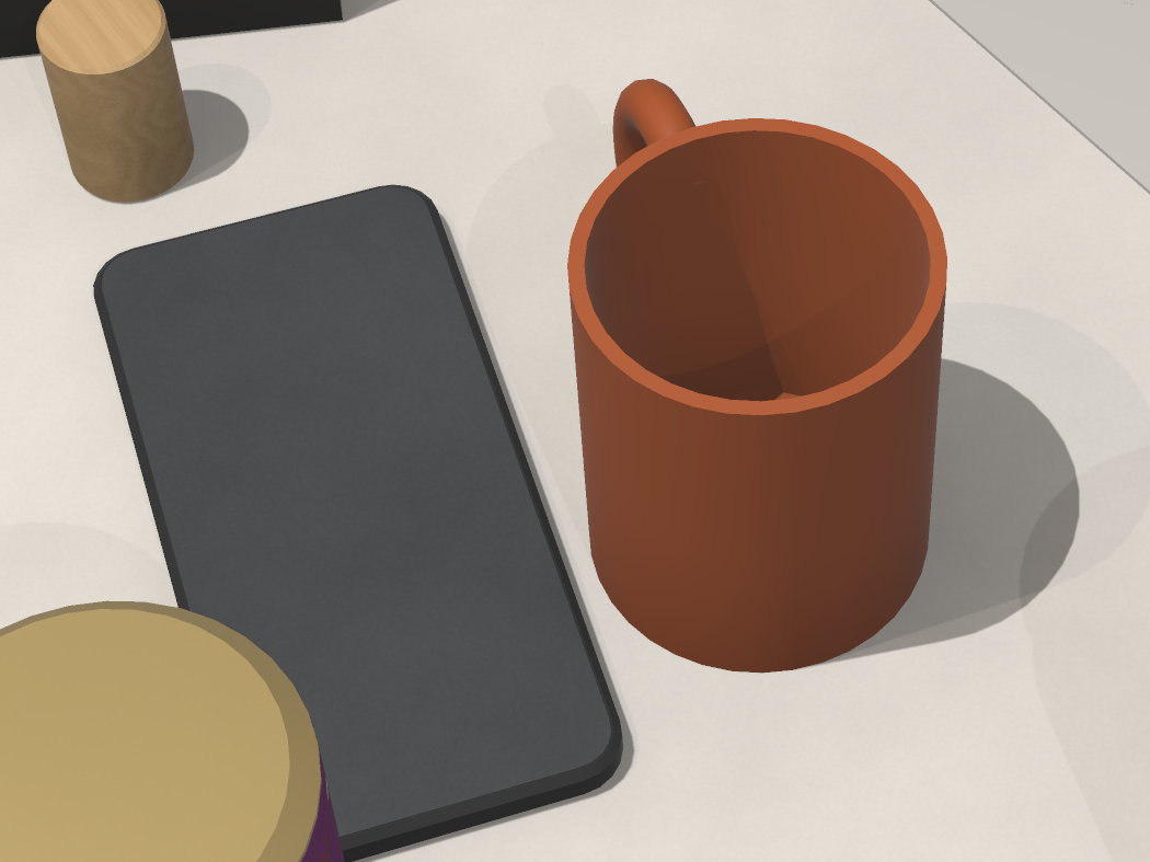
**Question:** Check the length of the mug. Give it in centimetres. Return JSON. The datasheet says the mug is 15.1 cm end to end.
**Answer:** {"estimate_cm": 15.1}

